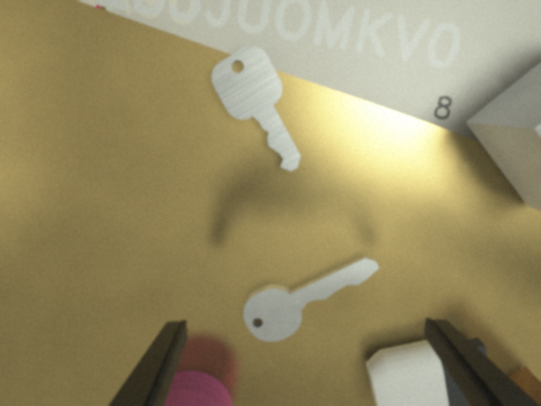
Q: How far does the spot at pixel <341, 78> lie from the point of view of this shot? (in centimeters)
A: 13.7 cm
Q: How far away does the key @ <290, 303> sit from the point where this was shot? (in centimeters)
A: 14.9 cm
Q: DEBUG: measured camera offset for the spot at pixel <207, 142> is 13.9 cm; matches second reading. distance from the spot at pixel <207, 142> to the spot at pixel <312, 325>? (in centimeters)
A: 7.9 cm
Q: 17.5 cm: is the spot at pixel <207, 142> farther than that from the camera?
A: No
